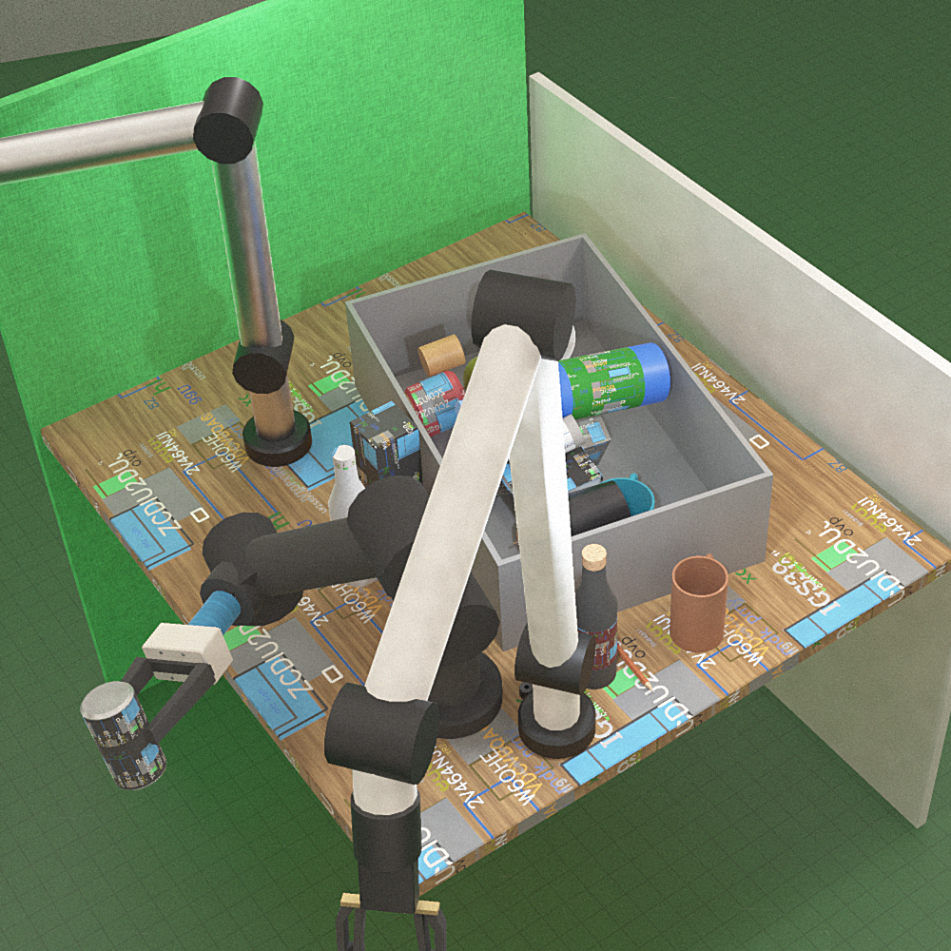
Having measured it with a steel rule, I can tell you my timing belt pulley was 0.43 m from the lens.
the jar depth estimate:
2.64 m
